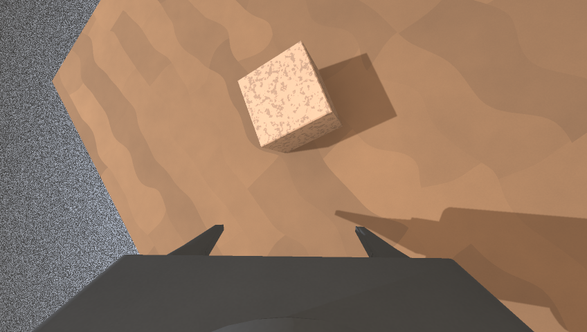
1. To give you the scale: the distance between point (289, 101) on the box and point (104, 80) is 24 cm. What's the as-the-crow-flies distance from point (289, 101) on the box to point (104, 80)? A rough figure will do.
I get 24 cm.
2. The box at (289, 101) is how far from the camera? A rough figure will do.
12 cm.
